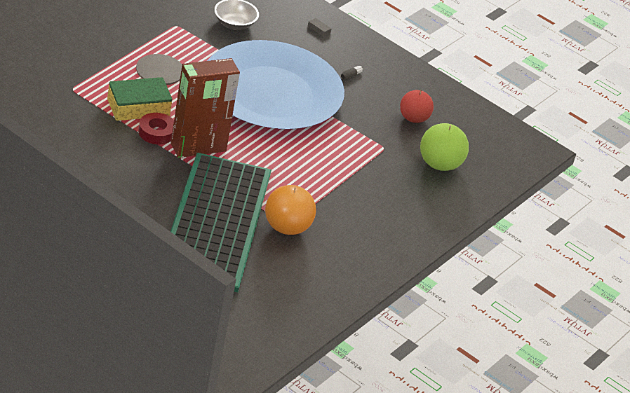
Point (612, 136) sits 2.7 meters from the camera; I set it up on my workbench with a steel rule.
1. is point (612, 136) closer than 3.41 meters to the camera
yep
